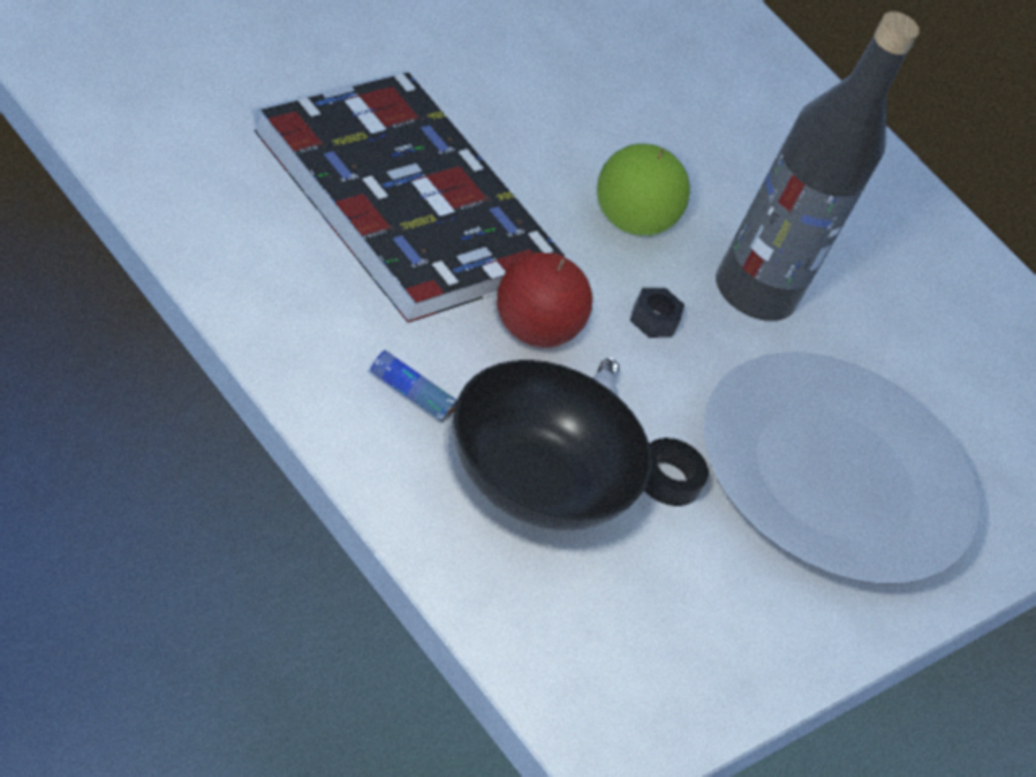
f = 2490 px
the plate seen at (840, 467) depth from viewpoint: 2 m.
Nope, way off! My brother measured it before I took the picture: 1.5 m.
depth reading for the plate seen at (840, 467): 1.5 m.
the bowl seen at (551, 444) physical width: 0.1 m.
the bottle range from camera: 1.5 m.
